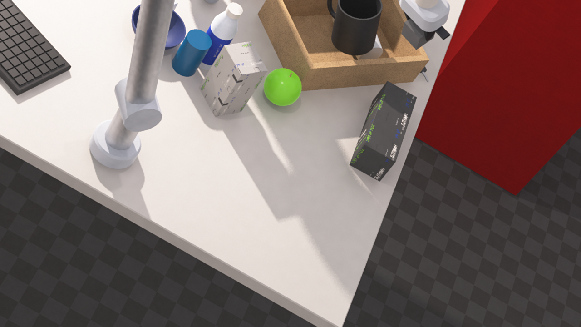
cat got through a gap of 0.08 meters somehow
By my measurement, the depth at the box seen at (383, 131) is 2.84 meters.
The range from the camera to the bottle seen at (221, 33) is 2.75 meters.
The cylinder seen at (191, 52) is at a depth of 2.75 meters.
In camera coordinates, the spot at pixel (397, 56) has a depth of 3.08 meters.
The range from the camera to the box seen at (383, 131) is 2.84 meters.
